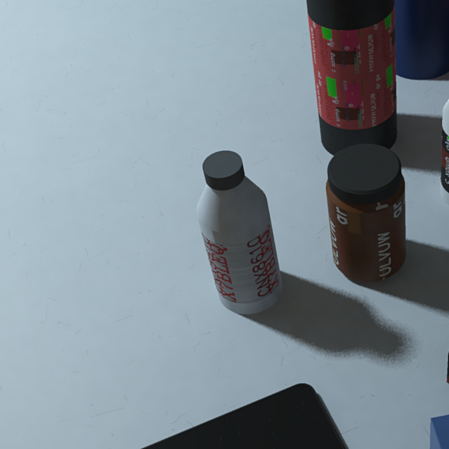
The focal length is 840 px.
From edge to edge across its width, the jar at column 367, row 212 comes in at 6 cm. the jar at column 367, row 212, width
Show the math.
True span ≈ 6.0 cm (from the question)
So the width is 6.0 cm.
